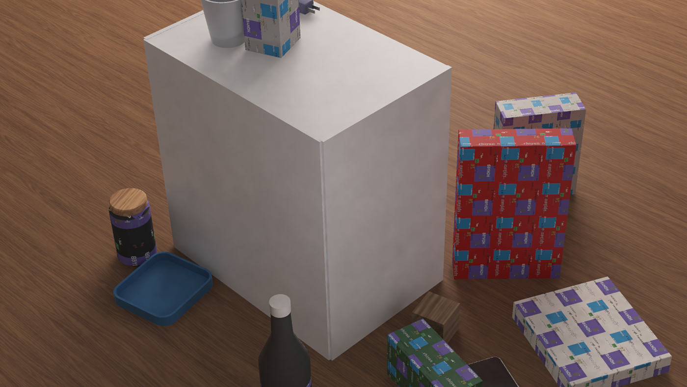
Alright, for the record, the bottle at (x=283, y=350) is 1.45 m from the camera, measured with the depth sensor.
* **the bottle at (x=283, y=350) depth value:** 1.45 m
